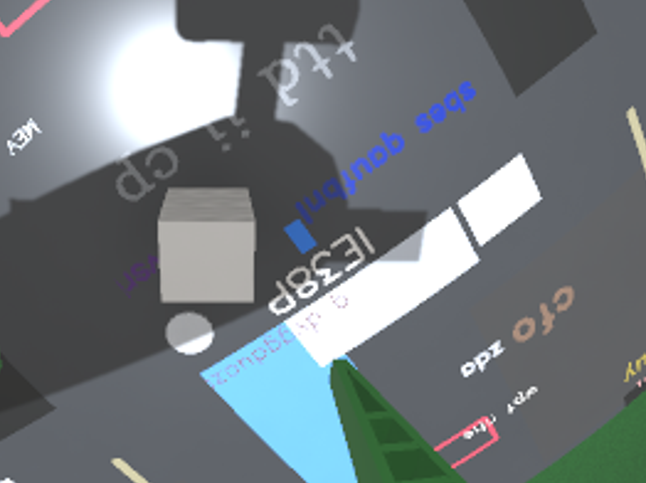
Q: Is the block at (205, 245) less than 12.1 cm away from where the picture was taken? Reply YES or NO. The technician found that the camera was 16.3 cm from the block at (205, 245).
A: NO.
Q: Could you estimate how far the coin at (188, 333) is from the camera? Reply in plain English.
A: 21.6 cm from the camera.
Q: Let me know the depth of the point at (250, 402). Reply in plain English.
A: The depth is 23.8 cm.
